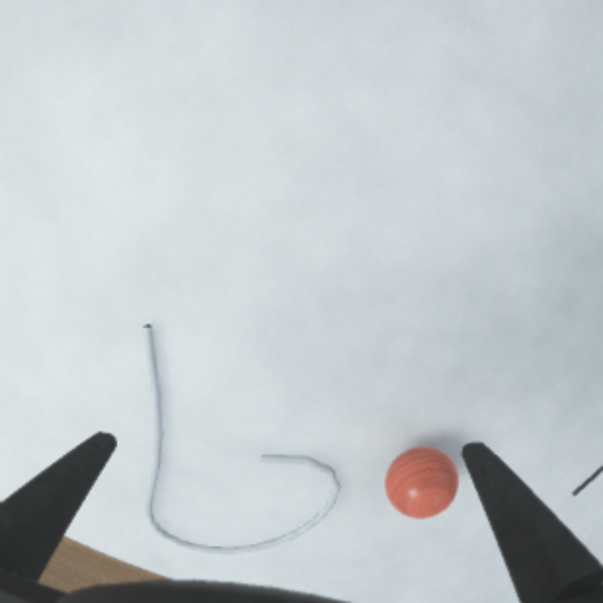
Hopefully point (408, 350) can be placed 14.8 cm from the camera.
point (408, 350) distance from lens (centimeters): 19.3
